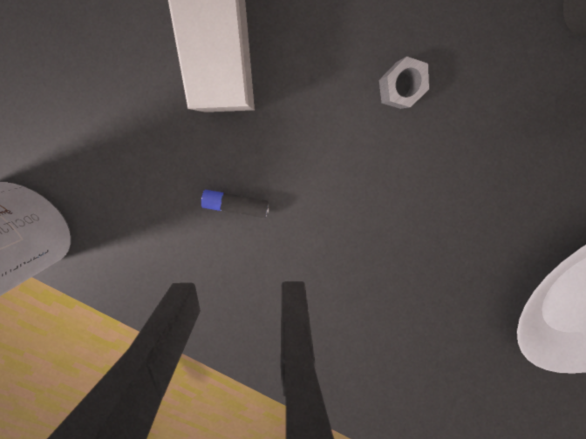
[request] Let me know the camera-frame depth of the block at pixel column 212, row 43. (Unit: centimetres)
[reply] 11.6 centimetres.
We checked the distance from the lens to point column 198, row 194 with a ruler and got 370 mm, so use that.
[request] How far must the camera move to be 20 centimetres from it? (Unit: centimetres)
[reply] 17 centimetres.
